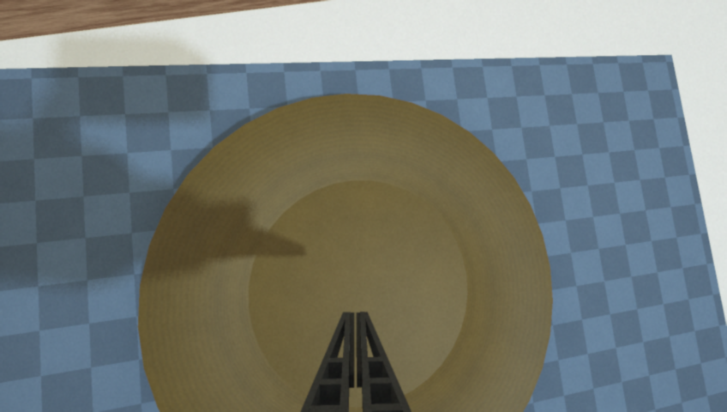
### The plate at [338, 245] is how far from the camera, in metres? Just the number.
0.163

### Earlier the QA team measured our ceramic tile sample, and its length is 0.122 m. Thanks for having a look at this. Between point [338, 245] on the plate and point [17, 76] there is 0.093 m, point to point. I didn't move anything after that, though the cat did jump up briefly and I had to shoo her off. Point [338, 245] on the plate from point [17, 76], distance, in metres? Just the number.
0.093

